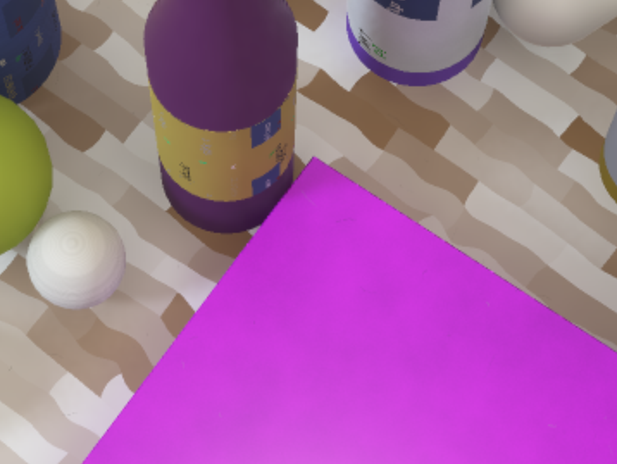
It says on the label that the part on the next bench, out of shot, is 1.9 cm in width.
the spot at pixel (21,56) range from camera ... 85.7 cm
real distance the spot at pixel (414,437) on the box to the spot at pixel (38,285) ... 17.2 cm
